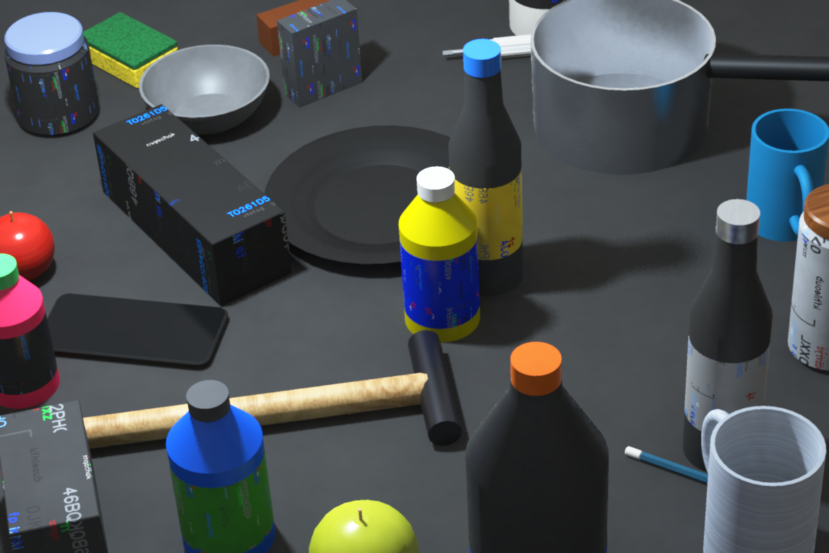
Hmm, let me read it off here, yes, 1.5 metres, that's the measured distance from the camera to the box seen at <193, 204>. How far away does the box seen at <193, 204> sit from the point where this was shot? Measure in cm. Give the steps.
Depth ≈ 150.0 cm (given)
No estimate is needed, so the answer is 150.0 cm.
